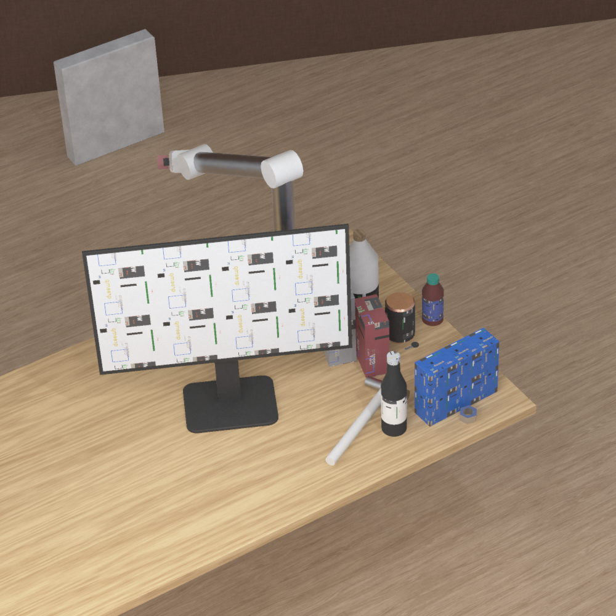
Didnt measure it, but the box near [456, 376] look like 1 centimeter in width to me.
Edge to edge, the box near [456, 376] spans 22 centimeters.
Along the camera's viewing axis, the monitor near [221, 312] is 439 centimeters out.
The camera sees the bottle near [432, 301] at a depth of 472 centimeters.
